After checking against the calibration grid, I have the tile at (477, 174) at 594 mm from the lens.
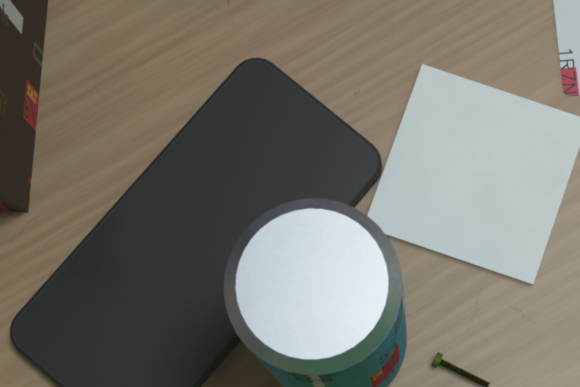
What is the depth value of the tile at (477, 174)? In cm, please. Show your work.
Distance = 59.4 cm (from the question)
There's nothing to calculate: the depth is 59.4 cm.
